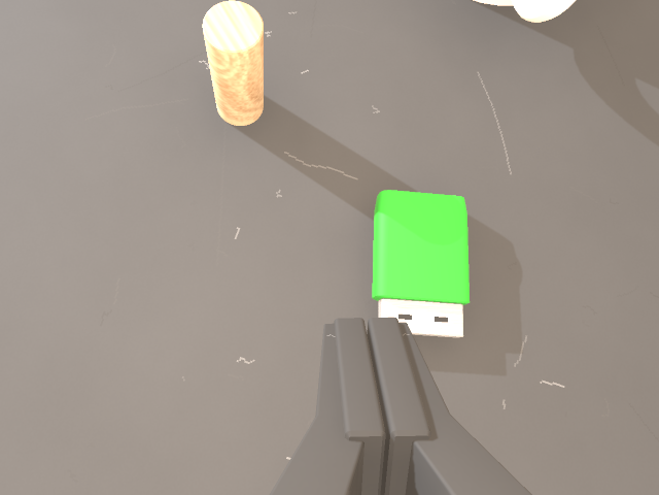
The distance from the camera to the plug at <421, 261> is 16.9 centimeters.
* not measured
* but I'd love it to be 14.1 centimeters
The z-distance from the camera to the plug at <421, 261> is 16.9 centimeters.
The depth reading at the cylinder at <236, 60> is 14.5 centimeters.
